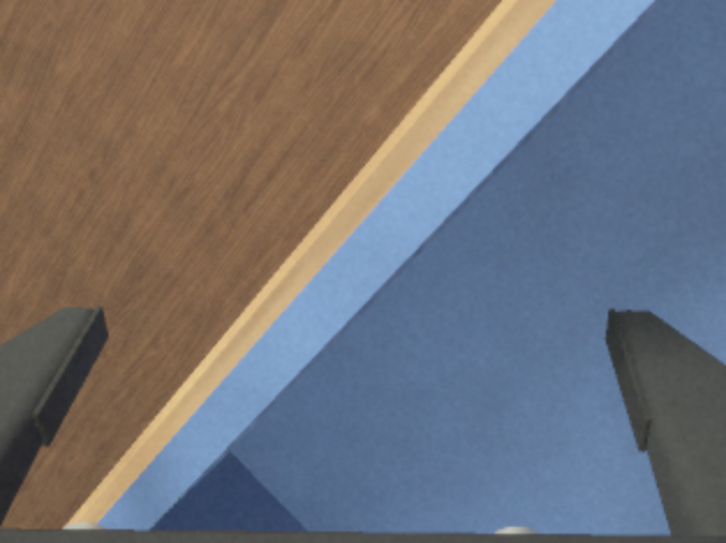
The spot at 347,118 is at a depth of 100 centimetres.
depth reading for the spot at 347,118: 100 centimetres
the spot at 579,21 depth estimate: 8.6 centimetres
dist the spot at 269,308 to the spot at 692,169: 9 centimetres
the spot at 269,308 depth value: 17.6 centimetres
